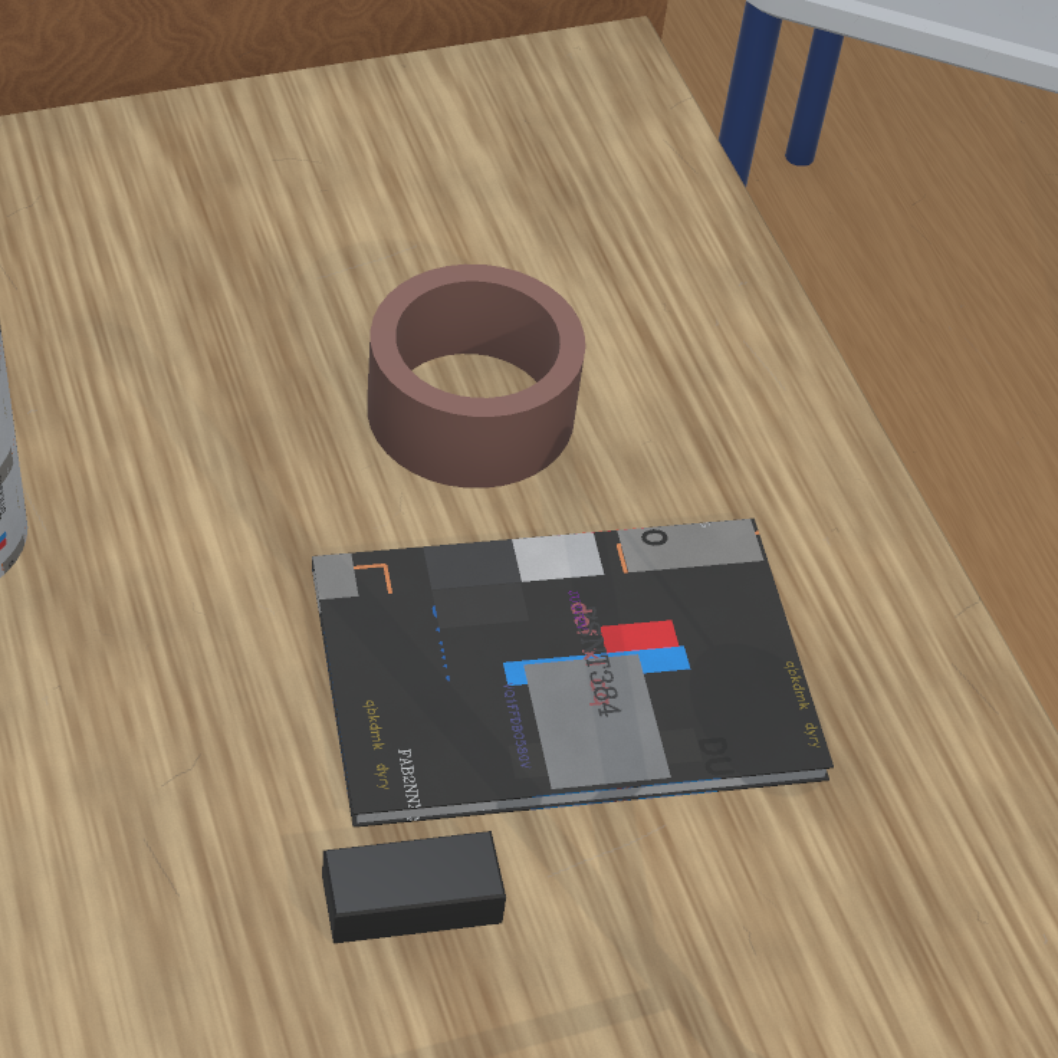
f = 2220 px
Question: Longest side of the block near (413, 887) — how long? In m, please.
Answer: 0.069

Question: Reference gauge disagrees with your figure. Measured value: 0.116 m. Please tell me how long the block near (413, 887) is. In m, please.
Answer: 0.116

